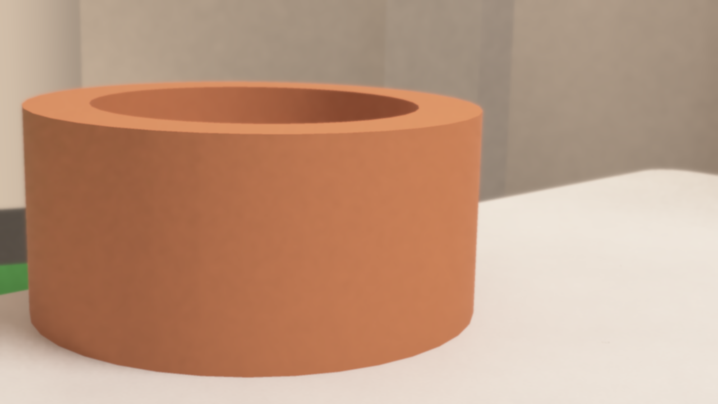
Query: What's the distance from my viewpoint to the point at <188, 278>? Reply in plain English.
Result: 8.4 in from the camera.
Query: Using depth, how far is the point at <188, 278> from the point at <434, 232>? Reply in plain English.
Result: Roughly 2 in.
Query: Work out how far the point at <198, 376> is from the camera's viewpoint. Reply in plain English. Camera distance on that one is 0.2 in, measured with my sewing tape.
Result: 0.2 in can't be right. It looks like about 8.5 in.
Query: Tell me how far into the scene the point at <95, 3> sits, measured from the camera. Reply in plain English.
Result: 209.2 in from the camera.
